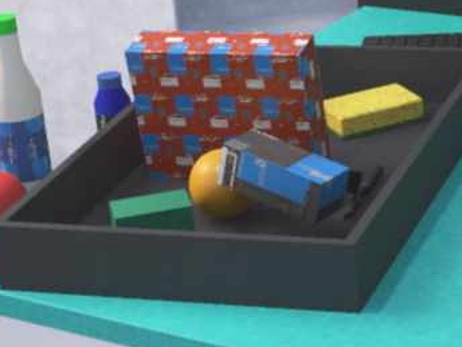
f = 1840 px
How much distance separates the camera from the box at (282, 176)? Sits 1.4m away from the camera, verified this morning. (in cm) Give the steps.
Depth ≈ 140.0 cm, as given
Answer: 140.0 cm
